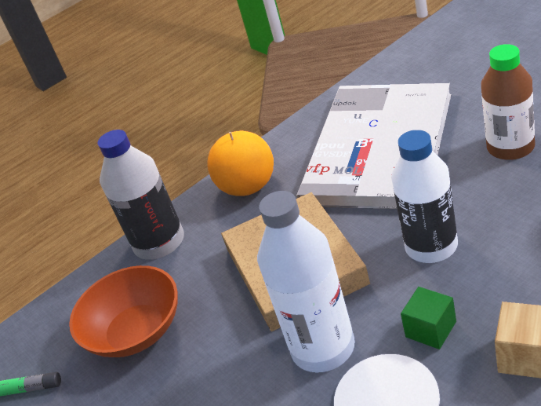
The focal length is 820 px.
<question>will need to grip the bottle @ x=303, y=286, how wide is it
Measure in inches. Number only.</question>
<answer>2.3</answer>
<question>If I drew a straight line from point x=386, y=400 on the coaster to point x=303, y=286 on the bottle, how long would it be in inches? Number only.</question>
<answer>5</answer>
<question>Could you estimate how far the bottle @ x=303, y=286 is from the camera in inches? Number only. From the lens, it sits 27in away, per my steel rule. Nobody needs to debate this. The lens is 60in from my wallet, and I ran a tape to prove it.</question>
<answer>27</answer>
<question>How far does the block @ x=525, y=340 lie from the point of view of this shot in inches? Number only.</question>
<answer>26.9</answer>
